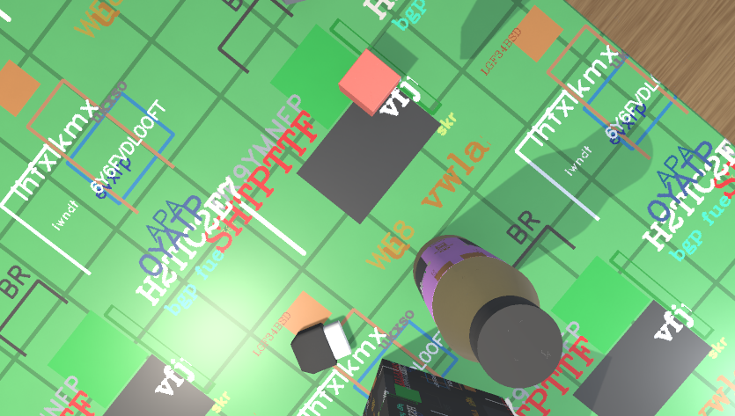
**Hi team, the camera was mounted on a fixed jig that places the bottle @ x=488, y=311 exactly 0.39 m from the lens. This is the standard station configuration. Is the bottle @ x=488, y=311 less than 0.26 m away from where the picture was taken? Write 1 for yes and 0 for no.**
0

